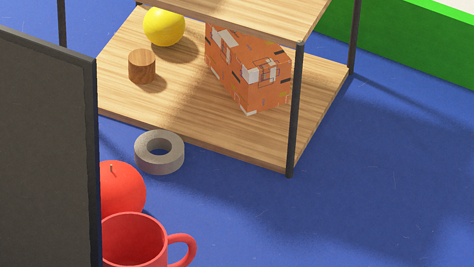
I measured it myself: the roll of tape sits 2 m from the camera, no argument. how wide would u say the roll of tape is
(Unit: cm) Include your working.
Distance: about 200.0 cm (from the question)
Edges: (134, 152), (184, 152)
Apparent span = 184 - 134 = 50 px
Focal length: about 1520 px
Actual span = distance * apparent span / focal length = 200.0 * 50 / 1520 = 6.6 cm
